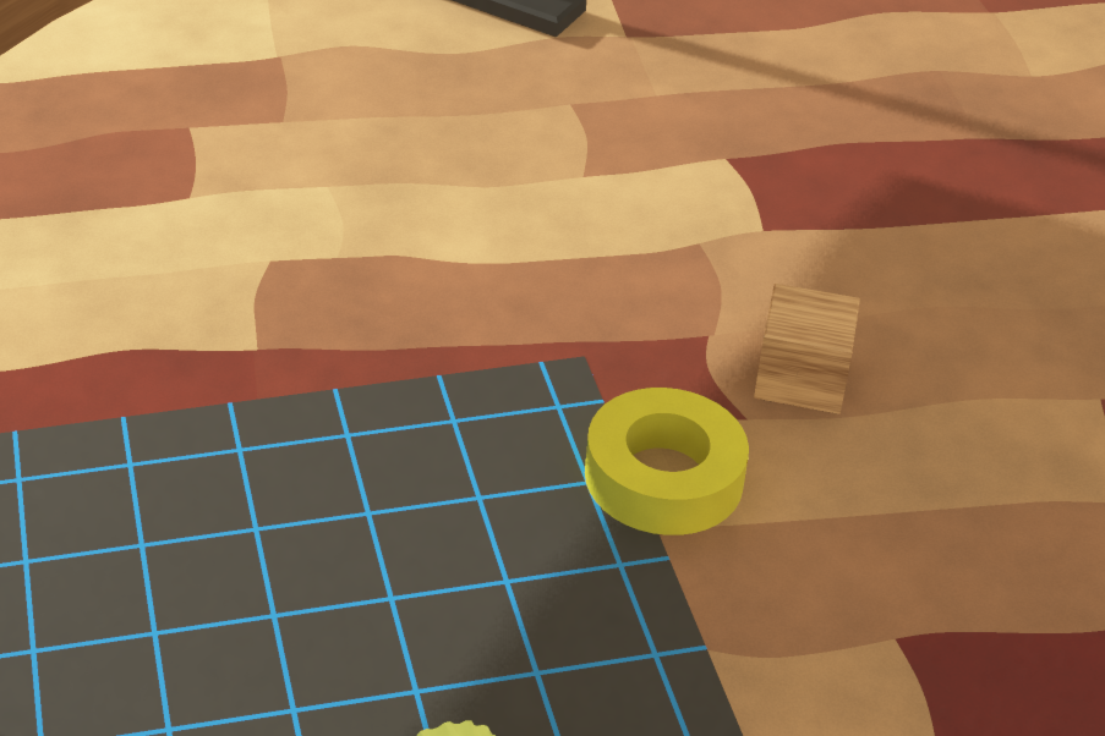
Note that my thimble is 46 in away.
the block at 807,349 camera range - 31.6 in
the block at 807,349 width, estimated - 1.3 in
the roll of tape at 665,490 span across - 2.3 in
